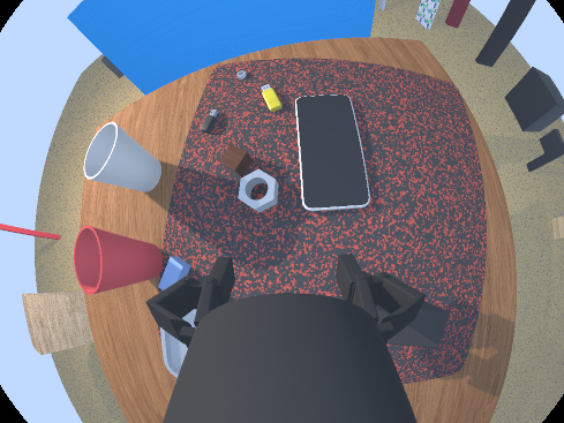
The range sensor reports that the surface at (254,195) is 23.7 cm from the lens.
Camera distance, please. It's 23.7 cm away.
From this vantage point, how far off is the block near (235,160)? Depth: 22.1 cm.
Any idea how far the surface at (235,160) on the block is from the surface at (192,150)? It comes to 9.1 cm.
